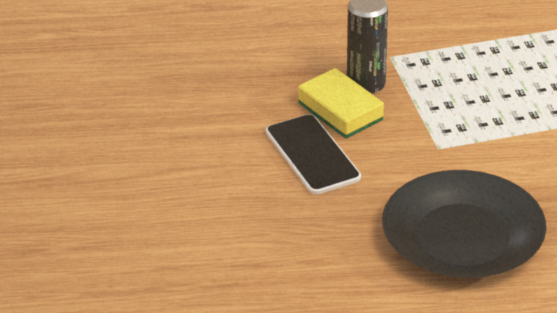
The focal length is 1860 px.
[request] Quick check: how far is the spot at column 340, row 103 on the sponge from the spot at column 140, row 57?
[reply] Around 0.31 m.
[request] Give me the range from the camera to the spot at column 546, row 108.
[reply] Roughly 2.47 m.
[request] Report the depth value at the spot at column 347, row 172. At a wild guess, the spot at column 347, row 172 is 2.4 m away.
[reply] About 2.36 m from the camera.
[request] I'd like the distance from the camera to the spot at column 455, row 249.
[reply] Looks like 2.25 m.
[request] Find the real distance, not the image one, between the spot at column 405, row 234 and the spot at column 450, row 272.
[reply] They're about 0.09 m apart.
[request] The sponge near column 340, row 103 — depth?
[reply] Roughly 2.44 m.
